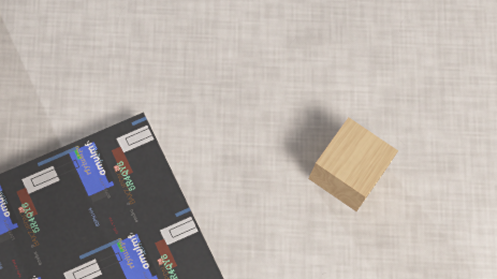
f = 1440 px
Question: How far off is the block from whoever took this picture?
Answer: It's roughly 42.4 inches from the lens.

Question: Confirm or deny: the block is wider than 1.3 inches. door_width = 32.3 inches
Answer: Yes.

